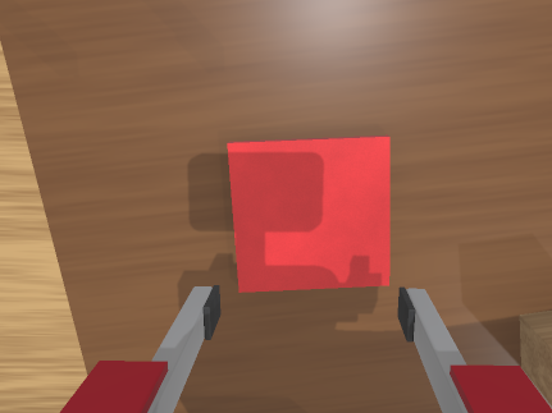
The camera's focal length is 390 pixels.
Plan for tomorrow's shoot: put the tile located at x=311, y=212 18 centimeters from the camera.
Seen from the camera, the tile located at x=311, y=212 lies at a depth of 21 centimeters.
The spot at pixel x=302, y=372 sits 25 centimeters from the camera.
